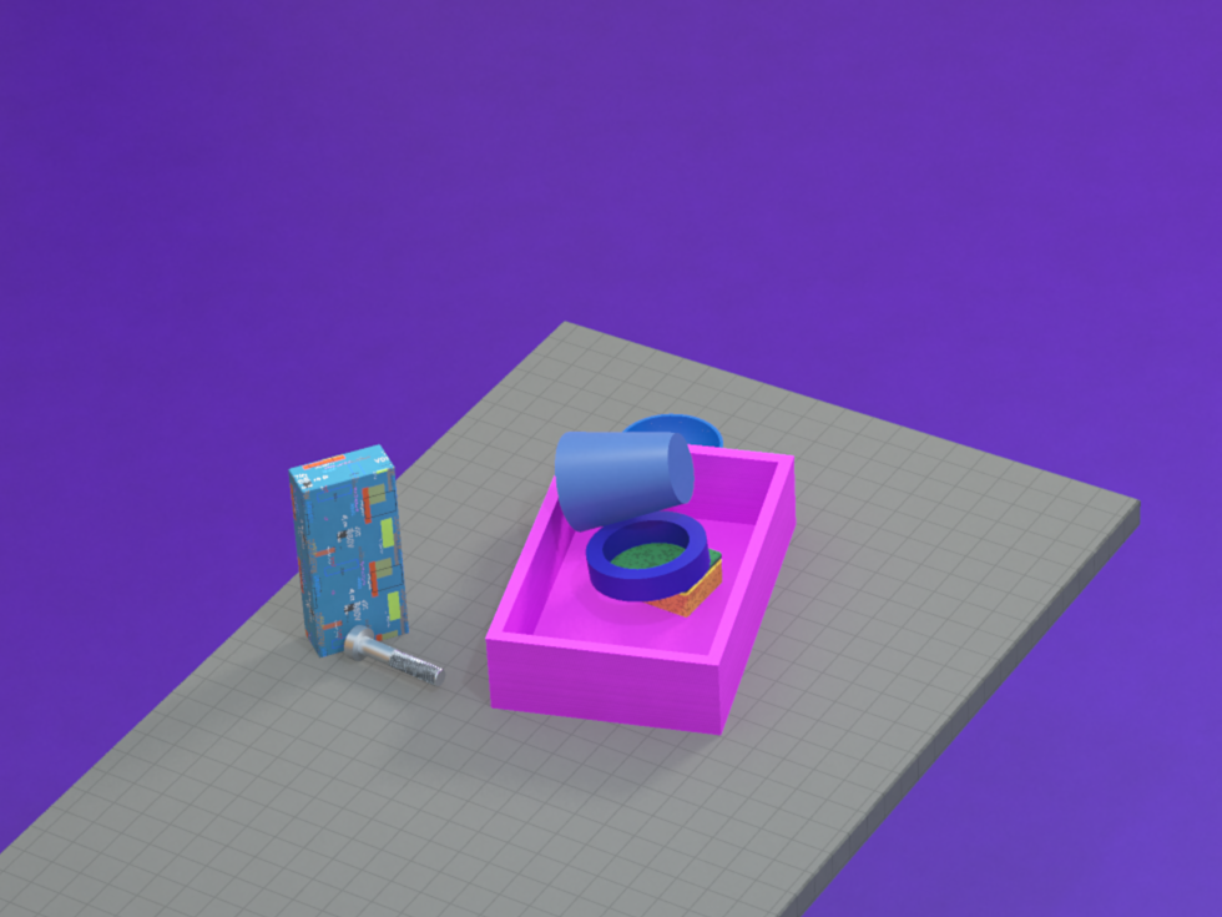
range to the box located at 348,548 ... 4.2m
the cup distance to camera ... 4.3m
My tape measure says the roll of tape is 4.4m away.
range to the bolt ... 4.4m
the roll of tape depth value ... 4.4m
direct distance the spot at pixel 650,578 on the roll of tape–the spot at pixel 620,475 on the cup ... 0.1m
